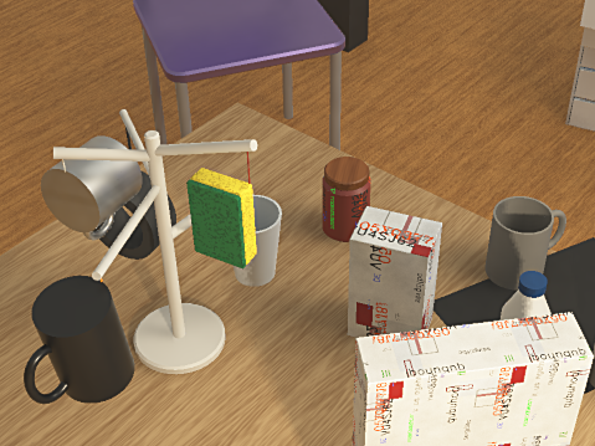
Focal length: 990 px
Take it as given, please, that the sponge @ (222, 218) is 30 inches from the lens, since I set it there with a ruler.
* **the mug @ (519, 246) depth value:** 37 inches.
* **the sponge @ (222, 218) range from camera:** 30 inches.
